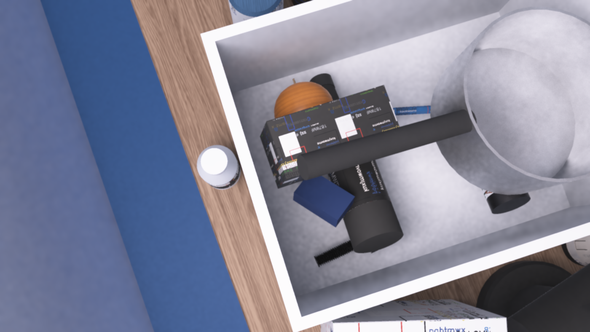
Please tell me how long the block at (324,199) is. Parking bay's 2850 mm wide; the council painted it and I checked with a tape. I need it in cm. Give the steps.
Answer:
Distance from the camera ≈ 70.2 cm
Edge pixels: (301, 183), (346, 212)
Apparent span = √((346 − 301)² + (212 − 183)²) = 54 px
Focal length ≈ 630 px
Real span = distance from the camera × apparent span / focal length = 70.2 × 54 / 630 = 6.0 cm
